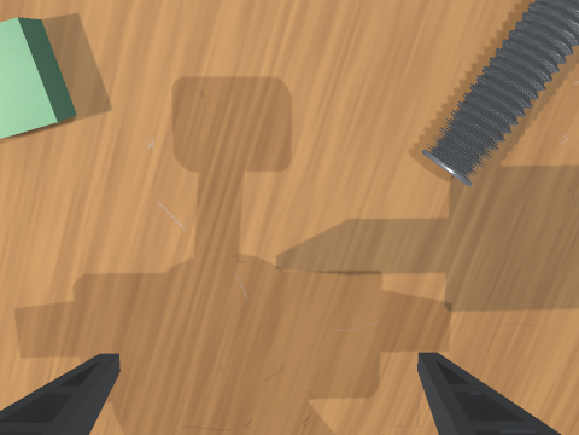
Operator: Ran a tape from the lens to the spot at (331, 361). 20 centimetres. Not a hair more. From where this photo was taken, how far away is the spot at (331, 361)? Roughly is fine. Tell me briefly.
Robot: 20 centimetres from the camera.
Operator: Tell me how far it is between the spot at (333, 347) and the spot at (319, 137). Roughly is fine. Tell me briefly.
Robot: It comes to 7 centimetres.
